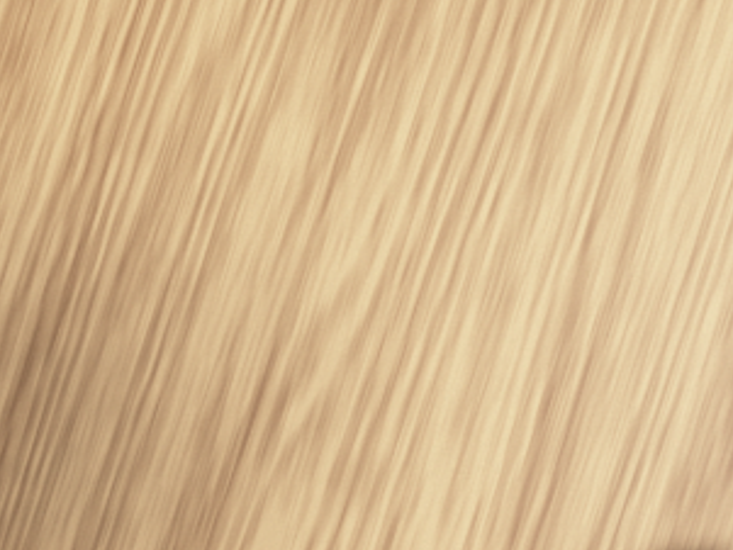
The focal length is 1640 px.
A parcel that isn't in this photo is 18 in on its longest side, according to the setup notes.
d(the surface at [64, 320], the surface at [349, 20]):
2.4 in
